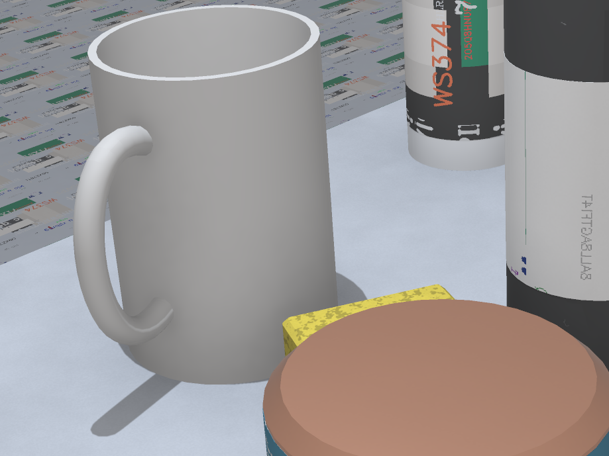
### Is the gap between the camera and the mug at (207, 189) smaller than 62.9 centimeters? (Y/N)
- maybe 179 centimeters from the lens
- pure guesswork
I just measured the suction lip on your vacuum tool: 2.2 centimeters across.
Y

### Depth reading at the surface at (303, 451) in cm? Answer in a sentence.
The camera is 29.1 centimeters from the surface at (303, 451).

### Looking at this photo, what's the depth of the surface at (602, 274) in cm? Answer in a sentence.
Its depth is about 47 centimeters.

